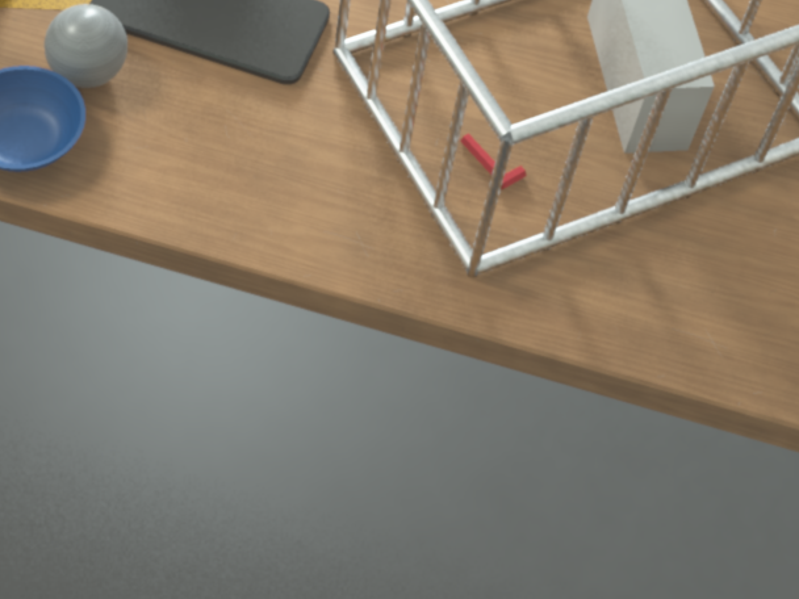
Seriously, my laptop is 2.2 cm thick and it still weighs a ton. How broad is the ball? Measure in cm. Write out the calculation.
Depth ≈ 111.0 cm
Endpoints: (51, 21), (120, 67)
Span in the image = √((120 − 51)² + (67 − 21)²) = 83 px
Focal length ≈ 1670 px
Actual span = depth × span in the image ÷ focal length = 111.0 × 83 ÷ 1670 = 5.5 cm
